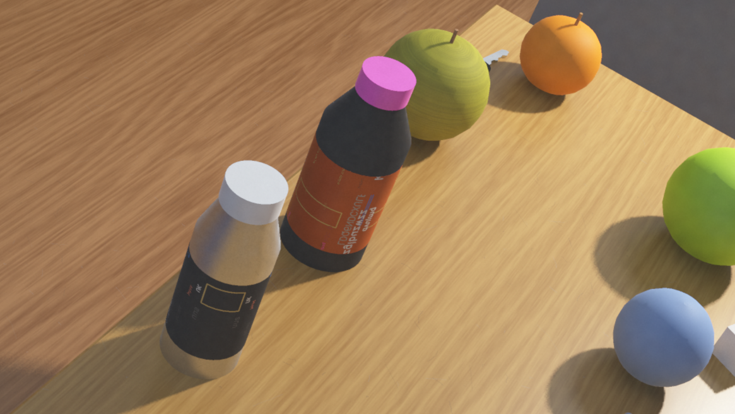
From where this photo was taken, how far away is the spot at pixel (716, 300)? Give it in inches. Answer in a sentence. The camera is 32.3 inches from the spot at pixel (716, 300).
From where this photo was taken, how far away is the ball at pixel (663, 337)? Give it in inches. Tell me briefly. Around 27.5 inches.
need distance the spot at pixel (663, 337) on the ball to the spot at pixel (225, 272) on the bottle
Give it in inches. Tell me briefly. Straight line: 10.3 inches.
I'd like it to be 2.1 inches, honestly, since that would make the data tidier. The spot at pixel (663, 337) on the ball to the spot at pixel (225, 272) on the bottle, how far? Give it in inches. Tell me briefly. Roughly 10.3 inches in a straight line.
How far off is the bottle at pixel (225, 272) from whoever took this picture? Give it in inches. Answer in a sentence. The depth is 23 inches.
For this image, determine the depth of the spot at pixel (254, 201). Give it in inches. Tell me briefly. Looks like 22.3 inches.
